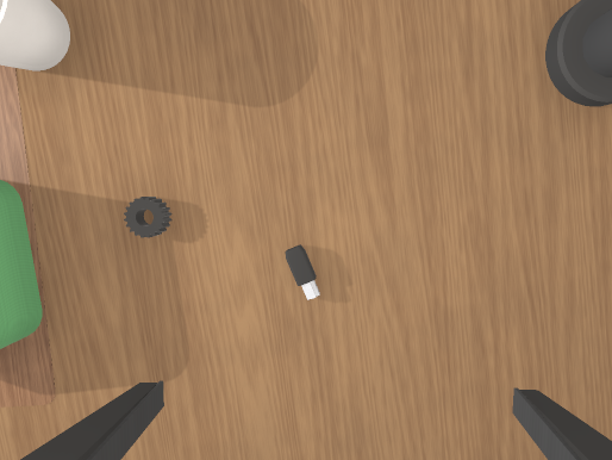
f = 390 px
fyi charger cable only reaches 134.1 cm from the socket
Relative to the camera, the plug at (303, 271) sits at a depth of 33.7 cm.
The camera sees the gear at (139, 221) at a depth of 34.9 cm.
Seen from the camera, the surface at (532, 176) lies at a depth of 32.6 cm.
